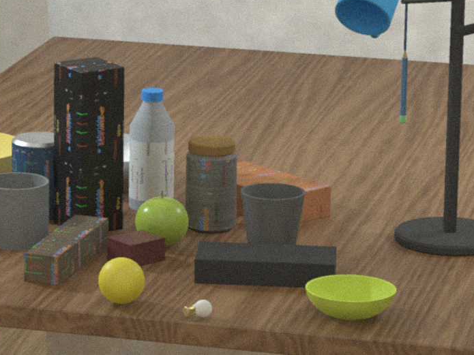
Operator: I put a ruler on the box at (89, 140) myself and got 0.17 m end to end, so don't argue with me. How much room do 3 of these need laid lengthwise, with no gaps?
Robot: 0.51 m
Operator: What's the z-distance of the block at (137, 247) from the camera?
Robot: 2.84 m
